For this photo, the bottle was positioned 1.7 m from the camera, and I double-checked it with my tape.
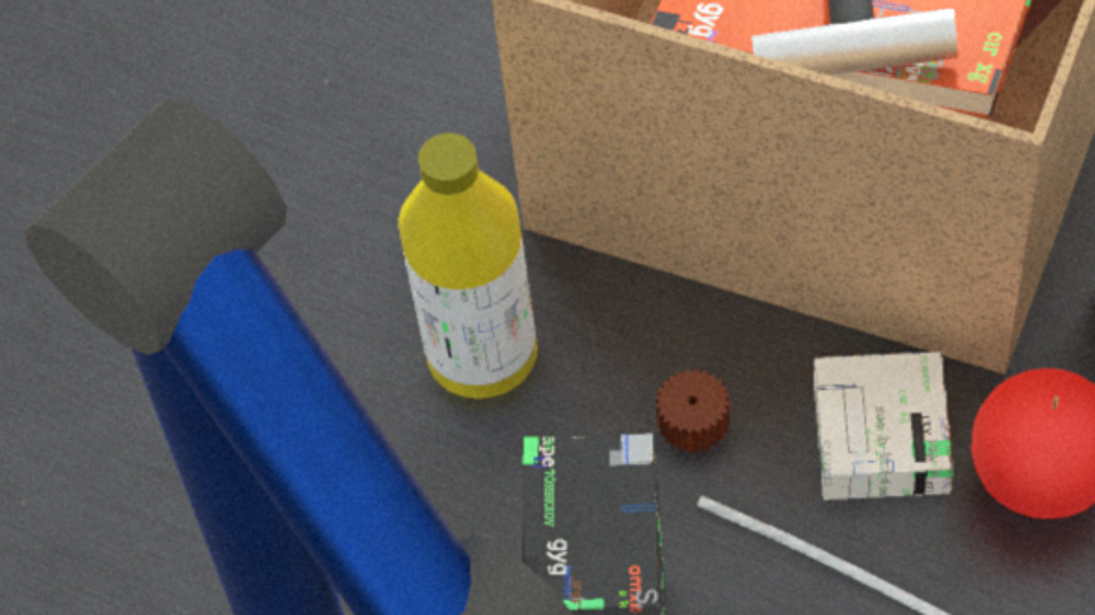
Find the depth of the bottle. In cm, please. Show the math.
Depth: about 170.0 cm, as given
Answer: 170.0 cm
